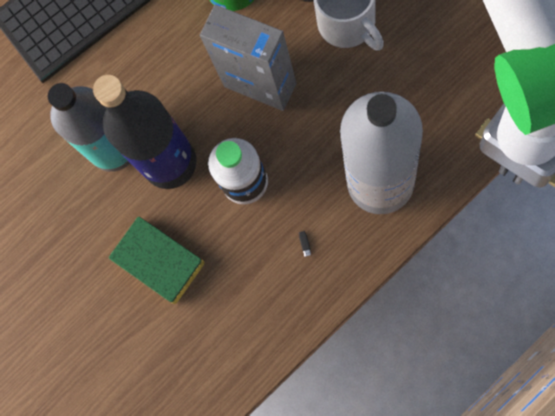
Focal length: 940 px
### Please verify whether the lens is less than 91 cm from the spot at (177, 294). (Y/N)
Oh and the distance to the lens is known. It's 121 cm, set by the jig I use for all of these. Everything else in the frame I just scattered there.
N.

